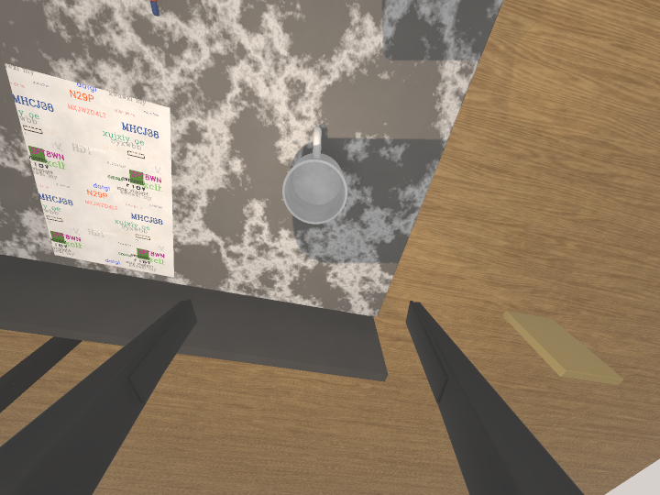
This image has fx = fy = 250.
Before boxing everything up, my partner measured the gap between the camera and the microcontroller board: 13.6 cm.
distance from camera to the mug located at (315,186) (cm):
40.2
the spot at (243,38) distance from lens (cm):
32.1
